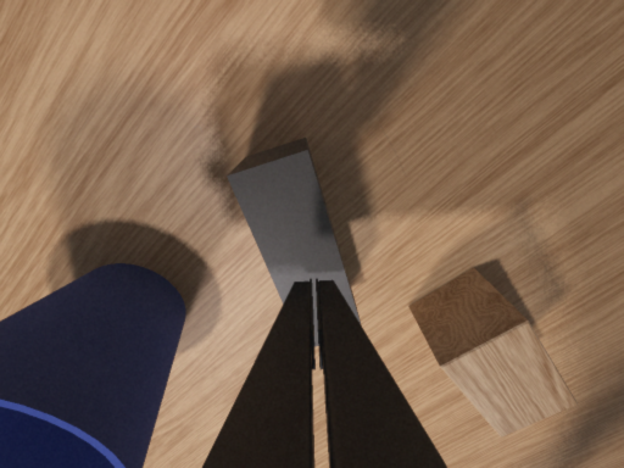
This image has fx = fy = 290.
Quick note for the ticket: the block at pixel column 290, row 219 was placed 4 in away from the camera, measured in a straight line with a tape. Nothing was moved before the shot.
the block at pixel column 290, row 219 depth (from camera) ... 4 in
